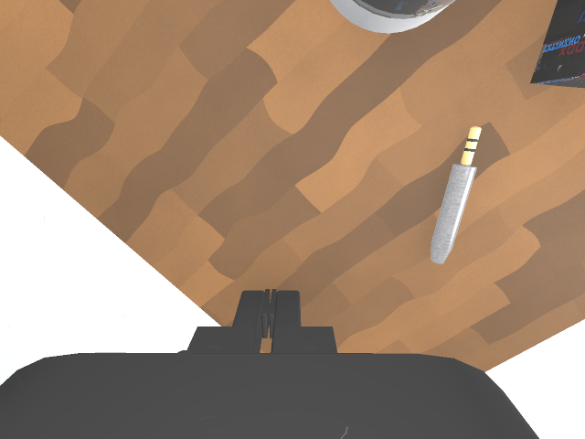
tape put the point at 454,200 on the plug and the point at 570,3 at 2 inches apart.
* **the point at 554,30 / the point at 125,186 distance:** 5 inches.
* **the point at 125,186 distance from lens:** 3 inches.
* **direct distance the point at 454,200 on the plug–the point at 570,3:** 2 inches.
